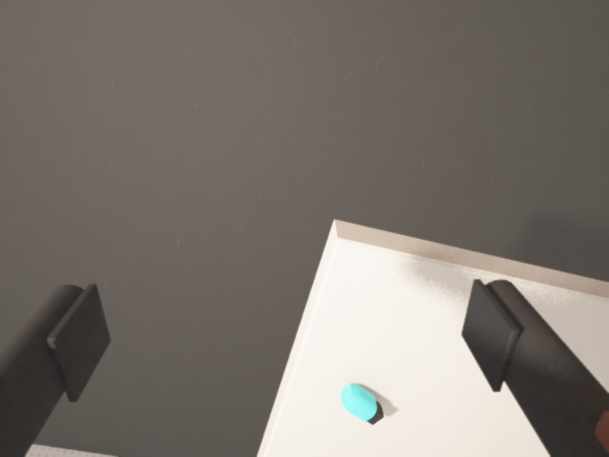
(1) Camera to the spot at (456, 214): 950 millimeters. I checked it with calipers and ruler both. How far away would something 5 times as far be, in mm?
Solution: 4750 millimeters
